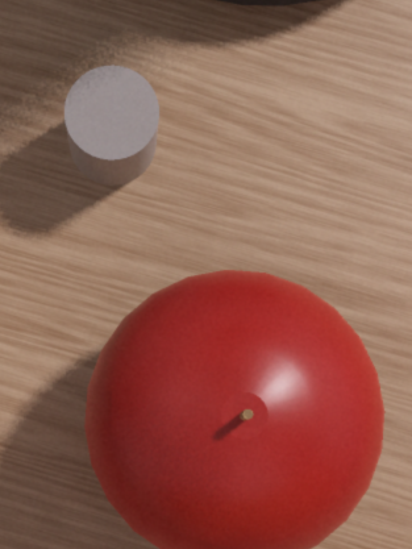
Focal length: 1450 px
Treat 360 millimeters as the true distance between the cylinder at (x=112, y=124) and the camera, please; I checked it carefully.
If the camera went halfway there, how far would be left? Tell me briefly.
That comes to 180 millimeters.

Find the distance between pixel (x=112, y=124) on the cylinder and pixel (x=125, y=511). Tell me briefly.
It comes to 95 millimeters.

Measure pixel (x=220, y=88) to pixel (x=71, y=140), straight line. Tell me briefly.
I get 53 millimeters.

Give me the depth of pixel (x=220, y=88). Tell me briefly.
397 millimeters.

